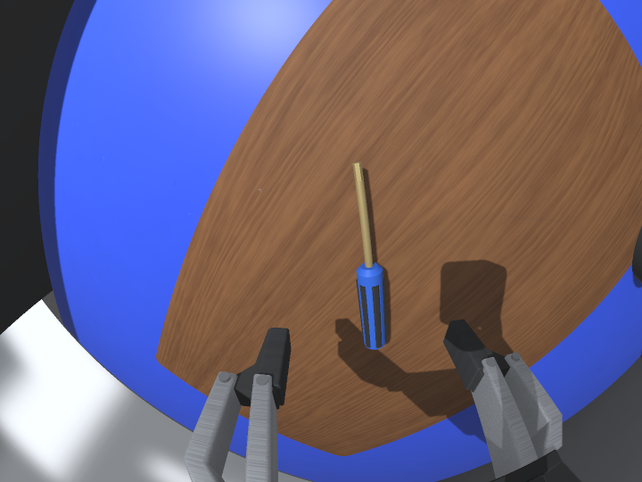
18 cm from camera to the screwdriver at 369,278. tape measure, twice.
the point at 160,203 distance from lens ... 20.9 cm
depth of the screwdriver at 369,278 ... 18 cm
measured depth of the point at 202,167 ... 18.8 cm
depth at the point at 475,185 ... 15.8 cm
